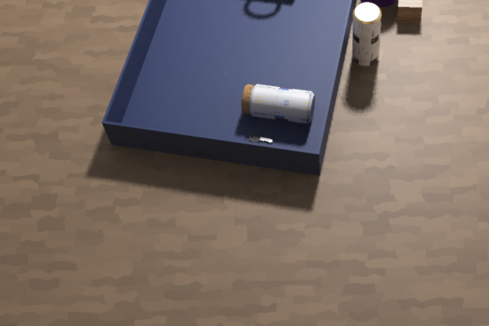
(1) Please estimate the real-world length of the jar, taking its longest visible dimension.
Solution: 13 centimeters.
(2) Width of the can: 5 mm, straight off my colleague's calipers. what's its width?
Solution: Roughly 5 centimeters. The 5 mm figure must have the wrong number or unit.
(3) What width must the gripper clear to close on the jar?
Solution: 6 centimeters.
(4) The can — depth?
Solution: 155 centimeters.
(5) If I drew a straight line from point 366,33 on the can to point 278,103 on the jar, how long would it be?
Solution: 21 centimeters.
